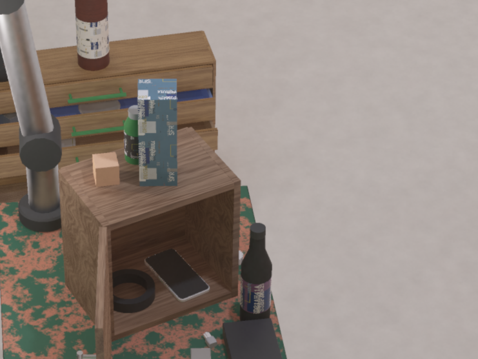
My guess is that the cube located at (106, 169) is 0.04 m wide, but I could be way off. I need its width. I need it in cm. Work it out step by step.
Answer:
Depth ≈ 314.0 cm
Opposite edges: (93, 170), (119, 168)
Apparent span = √((119 − 93)² + (170 − 168)²) = 26 px
Focal length ≈ 1680 px
True span = depth × apparent span ÷ focal length = 314.0 × 26 ÷ 1680 = 4.9 cm
